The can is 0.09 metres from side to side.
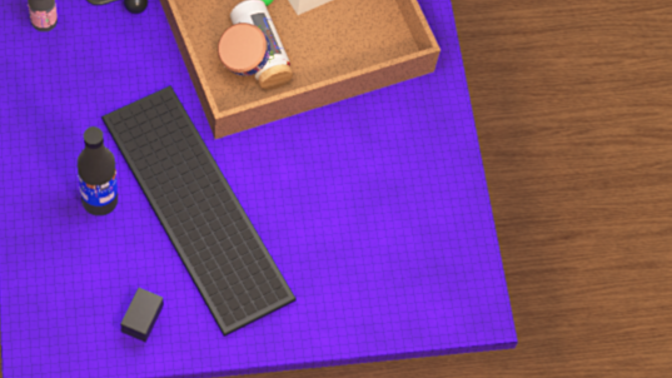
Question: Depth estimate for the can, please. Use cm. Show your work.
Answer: Physical size ≈ 9.0 cm (as stated)
Edges: (225, 30), (262, 68)
Size in the image = sqrt((262 - 225)^2 + (68 - 30)^2) = 53 px
Focal length ≈ 1590 px
Distance = focal length * physical size / size in the image = 1590 * 9.0 / 53 = 270.0 cm
